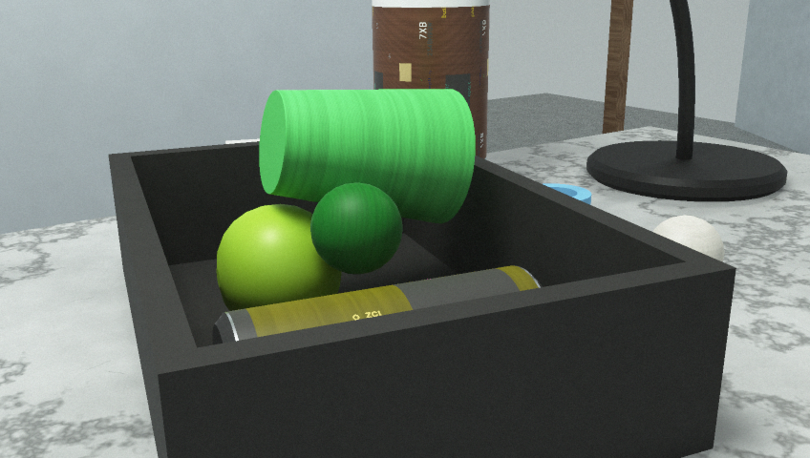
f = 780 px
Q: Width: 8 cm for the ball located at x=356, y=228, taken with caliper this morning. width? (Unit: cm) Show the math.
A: Actual size = 8.0 cm (your figure)
There's nothing to calculate: the width is 8.0 cm.
